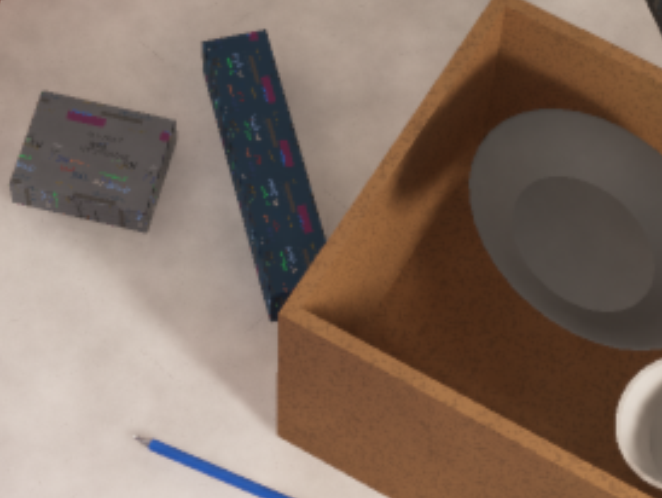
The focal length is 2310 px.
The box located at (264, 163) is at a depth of 4.9 feet.
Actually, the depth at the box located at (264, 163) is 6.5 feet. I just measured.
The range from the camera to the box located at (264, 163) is 6.5 feet.
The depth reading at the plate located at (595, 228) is 5.9 feet.
